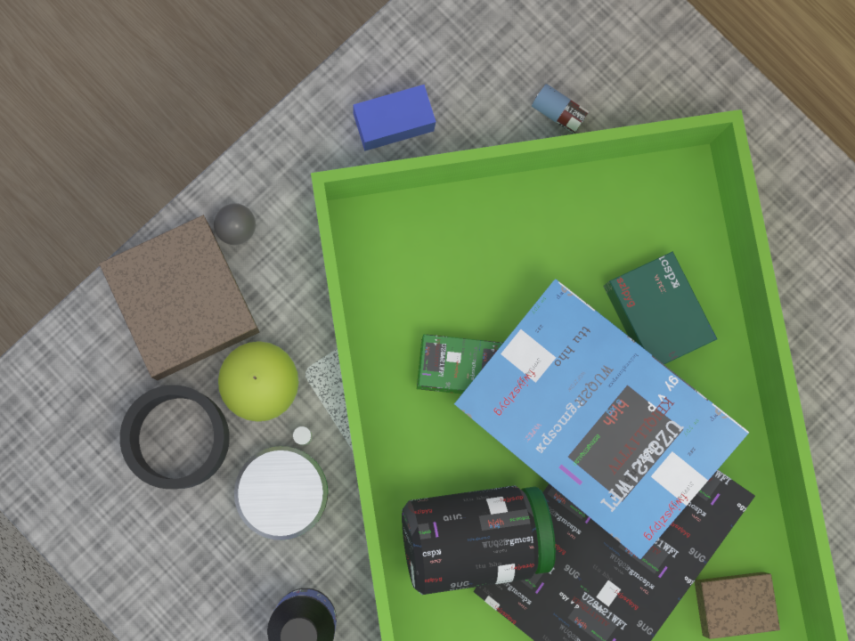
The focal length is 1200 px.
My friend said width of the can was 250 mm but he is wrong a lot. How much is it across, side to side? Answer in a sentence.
Edge to edge, the can spans 84 mm.
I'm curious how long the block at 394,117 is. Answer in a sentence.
The longest visible dimension of the block at 394,117 is 72 mm.
